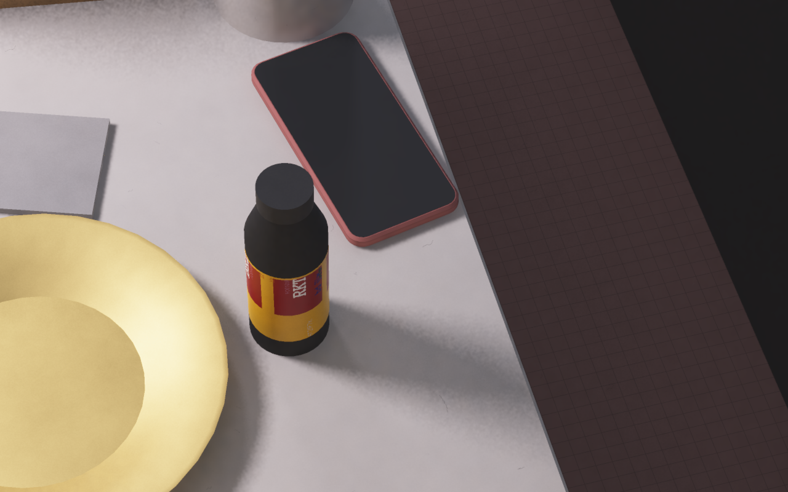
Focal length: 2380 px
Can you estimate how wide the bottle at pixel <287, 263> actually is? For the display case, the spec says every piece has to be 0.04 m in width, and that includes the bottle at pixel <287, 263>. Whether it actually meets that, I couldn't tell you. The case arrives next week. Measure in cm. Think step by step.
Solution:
Distance from the camera ≈ 124.8 cm
Edge pixels: (245, 261), (328, 258)
Apparent span = √((328 - 245)² + (261 - 258)²) = 83 px
Actual span = distance from the camera × apparent span / focal length = 124.8 × 83 / 2380 = 4.4 cm
